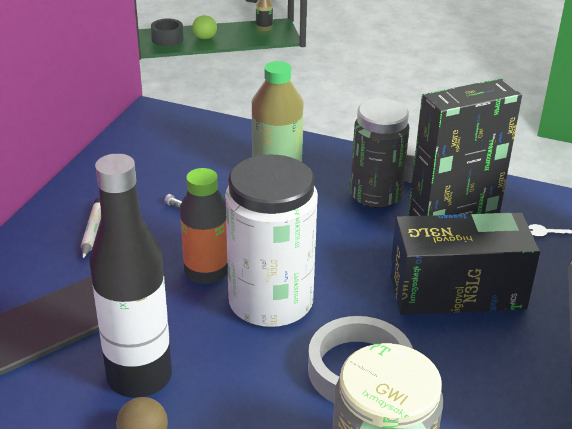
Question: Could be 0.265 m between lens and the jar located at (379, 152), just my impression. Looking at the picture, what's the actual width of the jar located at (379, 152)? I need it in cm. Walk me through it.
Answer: Depth ≈ 103.1 cm
Opposite edges: (352, 150), (406, 155)
Size in pixels = √((406 − 352)² + (155 − 150)²) = 54 px
Focal length ≈ 920 px
Real size = depth × size in pixels / focal length = 103.1 × 54 / 920 = 6.1 cm
